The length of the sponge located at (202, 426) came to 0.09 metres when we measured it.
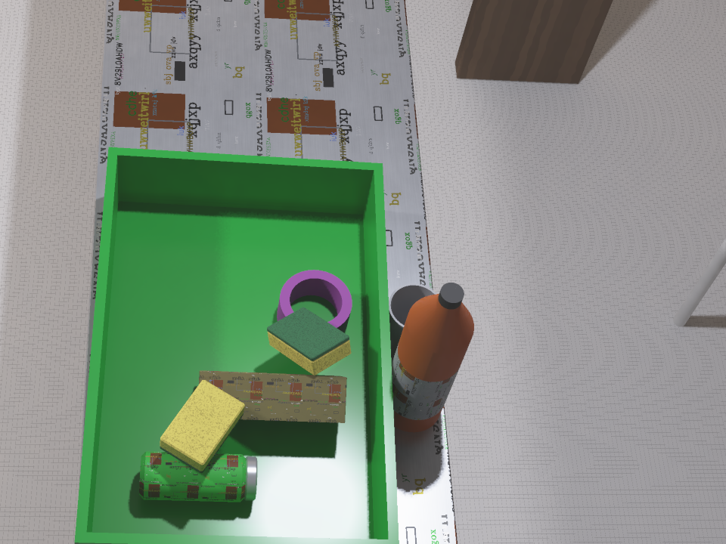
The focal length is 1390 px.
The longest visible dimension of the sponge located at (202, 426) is 0.09 metres.
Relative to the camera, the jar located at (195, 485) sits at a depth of 1.55 metres.
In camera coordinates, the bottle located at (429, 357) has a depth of 1.52 metres.
